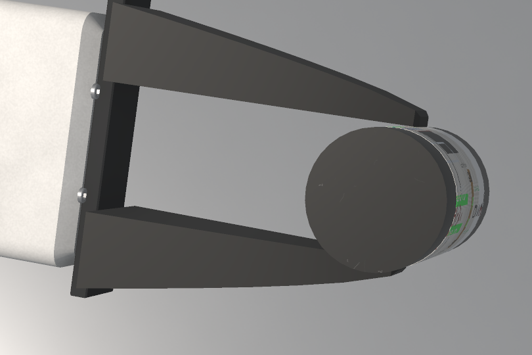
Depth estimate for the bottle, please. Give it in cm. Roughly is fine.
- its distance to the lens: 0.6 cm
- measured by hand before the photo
It looks closer to 49 cm, so I'd double-check that 0.6 cm.
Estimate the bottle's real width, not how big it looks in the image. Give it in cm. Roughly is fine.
4 cm
